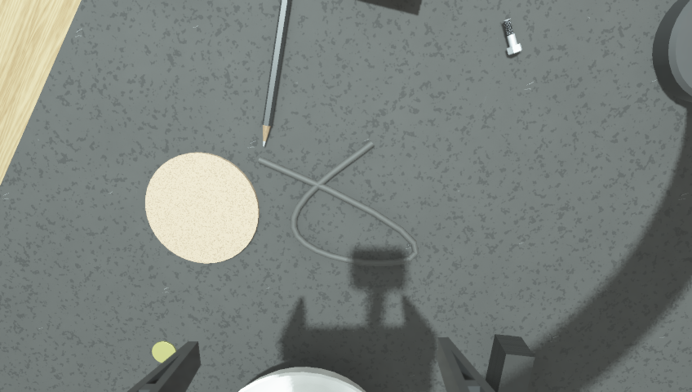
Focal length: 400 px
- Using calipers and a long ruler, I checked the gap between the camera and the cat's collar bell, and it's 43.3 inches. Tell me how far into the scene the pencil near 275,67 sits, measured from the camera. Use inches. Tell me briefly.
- Roughly 12.5 inches from the viewpoint.
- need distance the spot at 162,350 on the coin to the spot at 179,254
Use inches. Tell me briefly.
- Estimated: 4.2 inches.
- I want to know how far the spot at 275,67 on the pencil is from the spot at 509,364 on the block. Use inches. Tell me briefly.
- I get 12.7 inches.
